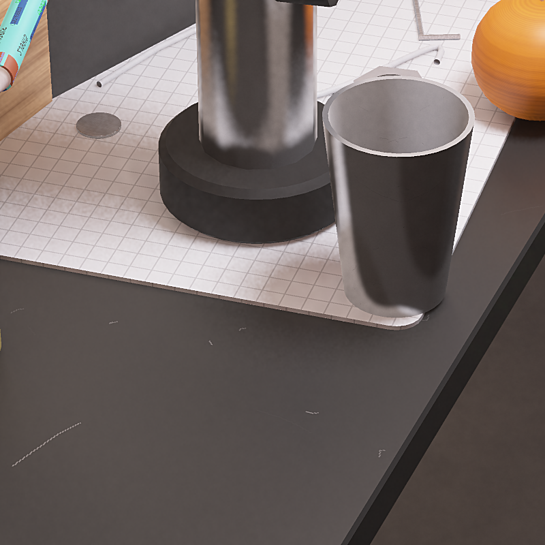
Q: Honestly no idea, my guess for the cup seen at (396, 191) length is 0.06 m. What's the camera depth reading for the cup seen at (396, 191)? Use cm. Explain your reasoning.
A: Real size ≈ 12.3 cm
Opposite edges: (393, 75), (423, 312)
Apparent size = √((423 - 393)² + (312 - 75)²) = 239 px
Focal length ≈ 2770 px
Depth = focal length × real size / apparent size = 2770 × 12.3 / 239 = 142.6 cm
